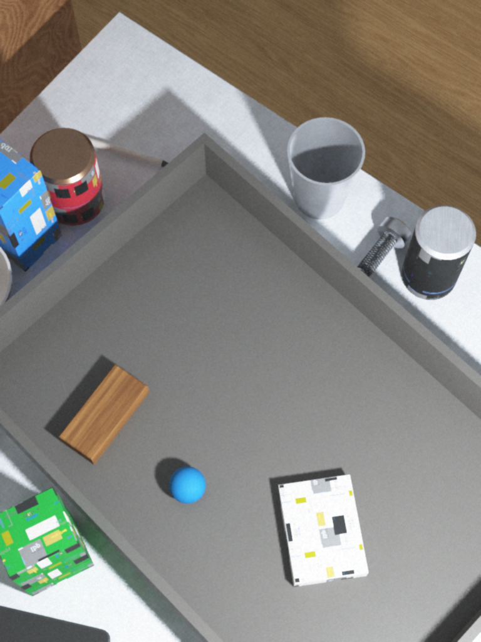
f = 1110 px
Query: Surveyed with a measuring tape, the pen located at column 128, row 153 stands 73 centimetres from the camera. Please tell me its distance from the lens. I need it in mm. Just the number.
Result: 730
